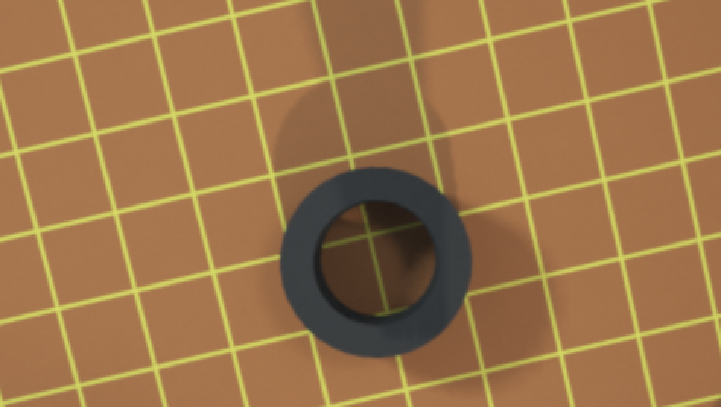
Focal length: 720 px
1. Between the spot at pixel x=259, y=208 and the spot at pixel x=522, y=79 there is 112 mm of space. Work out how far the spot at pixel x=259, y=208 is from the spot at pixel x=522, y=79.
112 mm, as you mentioned.
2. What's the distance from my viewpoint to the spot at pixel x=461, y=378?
The camera is 274 mm from the spot at pixel x=461, y=378.
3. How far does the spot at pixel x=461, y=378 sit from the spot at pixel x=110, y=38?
187 mm
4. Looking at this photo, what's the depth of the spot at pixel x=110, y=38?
That's 284 mm.
